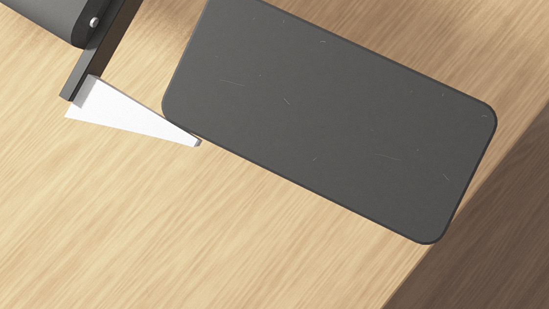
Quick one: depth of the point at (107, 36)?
34.3 cm.

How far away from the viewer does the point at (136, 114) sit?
34.4 cm.

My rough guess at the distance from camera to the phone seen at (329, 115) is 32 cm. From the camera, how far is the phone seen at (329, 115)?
33.1 cm.

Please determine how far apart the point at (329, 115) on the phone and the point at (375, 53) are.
3.5 cm.

